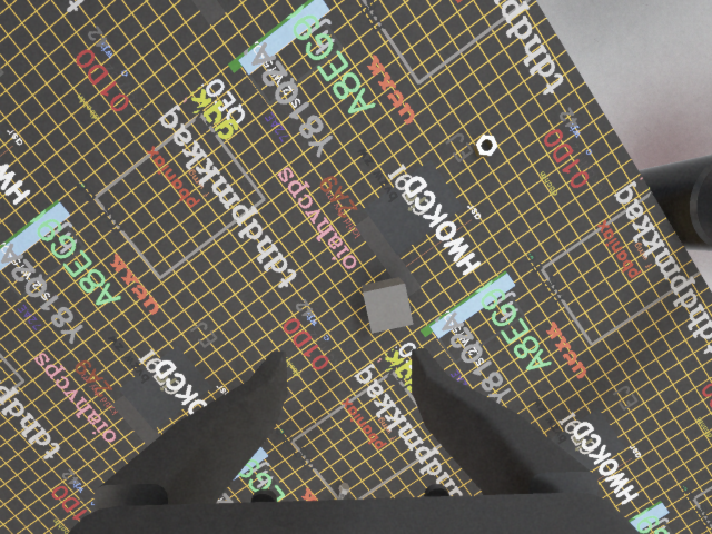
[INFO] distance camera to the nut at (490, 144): 28 cm
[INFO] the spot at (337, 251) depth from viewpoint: 30 cm
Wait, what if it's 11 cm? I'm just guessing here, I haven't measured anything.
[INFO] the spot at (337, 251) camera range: 30 cm
